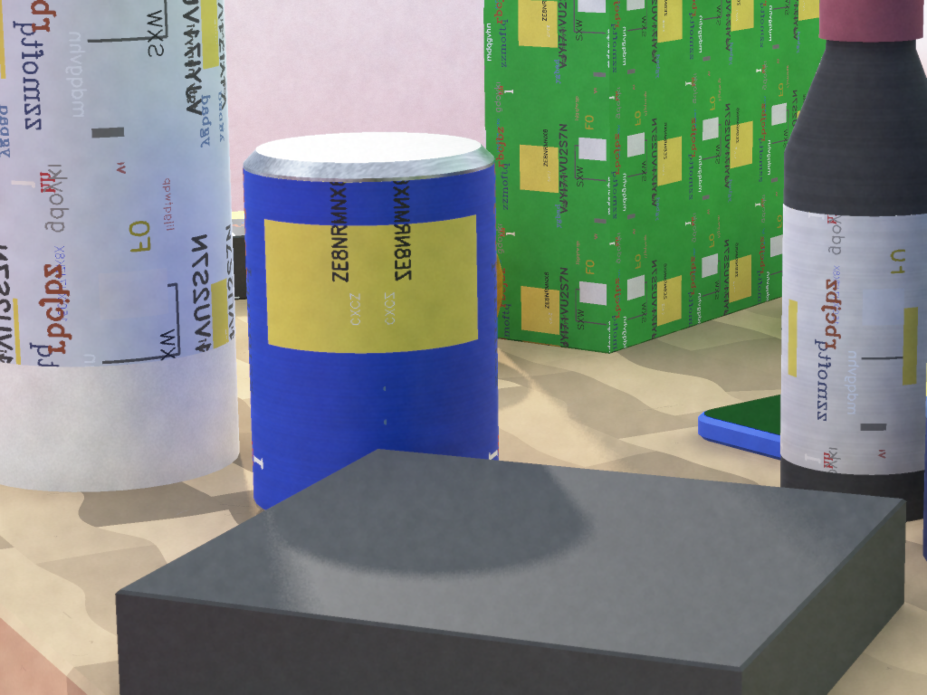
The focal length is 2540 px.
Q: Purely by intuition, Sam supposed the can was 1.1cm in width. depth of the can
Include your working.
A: Real span ≈ 7.3 cm
Opposite edges: (248, 324), (496, 315)
Span in the image = sqrt((496 - 248)^2 + (324 - 315)^2) = 248 px
Depth = focal length * real span / span in the image = 2540 * 7.3 / 248 = 74.8 cm
